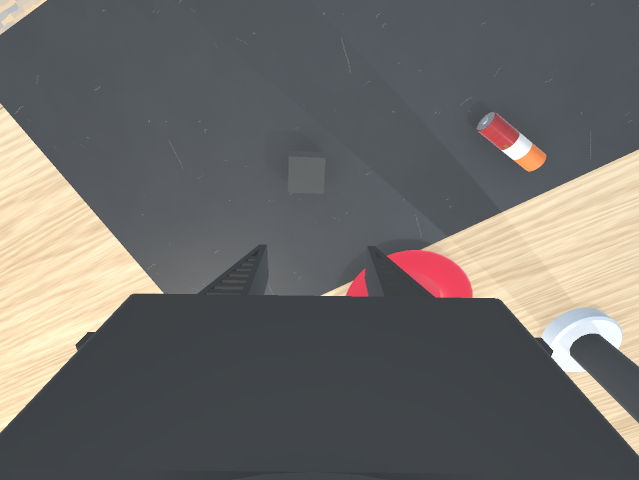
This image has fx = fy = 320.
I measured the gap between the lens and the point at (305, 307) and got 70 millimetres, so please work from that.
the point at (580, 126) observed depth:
318 millimetres
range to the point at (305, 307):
70 millimetres
